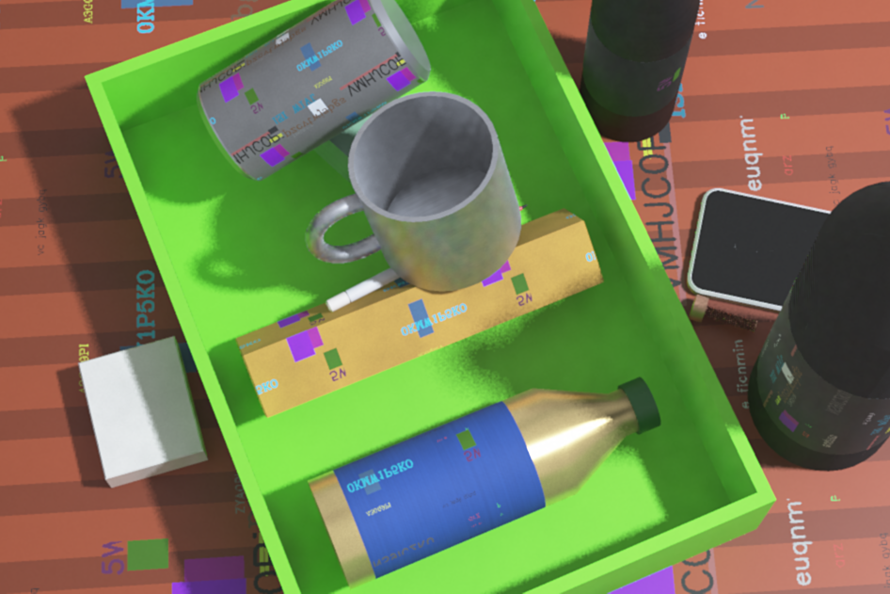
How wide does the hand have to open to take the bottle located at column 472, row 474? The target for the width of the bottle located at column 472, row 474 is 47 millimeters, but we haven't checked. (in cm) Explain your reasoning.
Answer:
Depth ≈ 107.3 cm
Edges: (468, 414), (512, 520)
Span in the image = √((512 − 468)² + (520 − 414)²) = 115 px
Focal length ≈ 1950 px
Real span = depth × span in the image ÷ focal length = 107.3 × 115 ÷ 1950 = 6.3 cm
